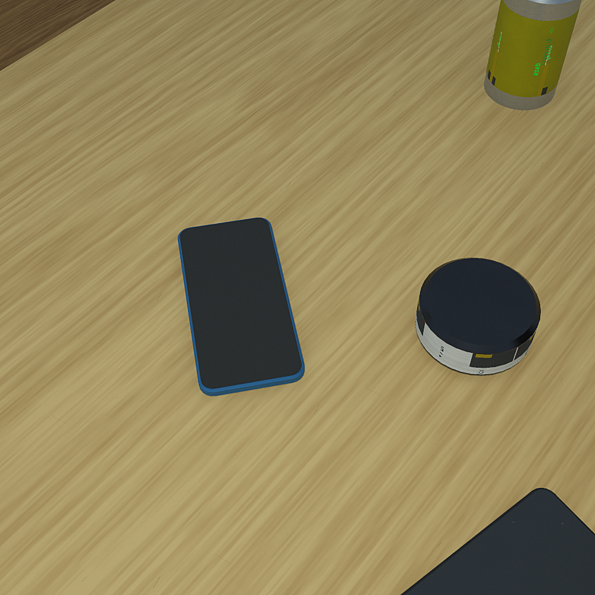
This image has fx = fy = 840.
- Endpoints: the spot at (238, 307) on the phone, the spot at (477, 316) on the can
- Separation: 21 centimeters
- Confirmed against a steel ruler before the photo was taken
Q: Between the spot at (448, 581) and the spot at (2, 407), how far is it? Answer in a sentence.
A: The spot at (2, 407) and the spot at (448, 581) are 38.8 centimeters apart.
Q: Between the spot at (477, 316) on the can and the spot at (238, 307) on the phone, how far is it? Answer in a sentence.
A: The straight-line distance between the spot at (238, 307) on the phone and the spot at (477, 316) on the can is 21 centimeters.
